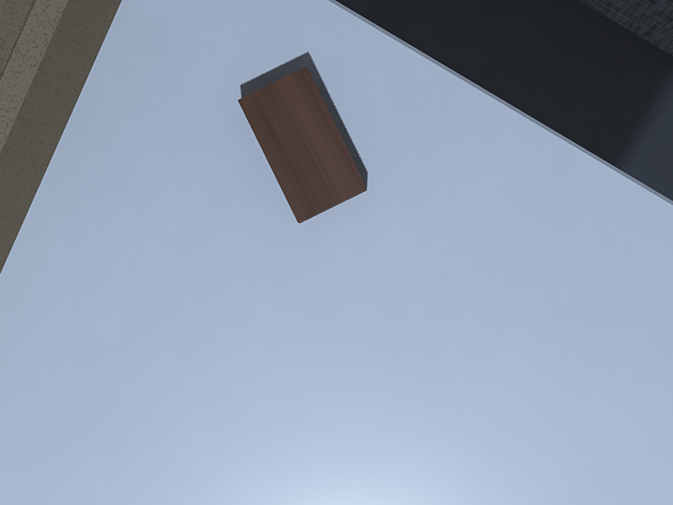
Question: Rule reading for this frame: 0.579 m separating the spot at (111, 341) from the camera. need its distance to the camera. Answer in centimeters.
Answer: 57.9 cm

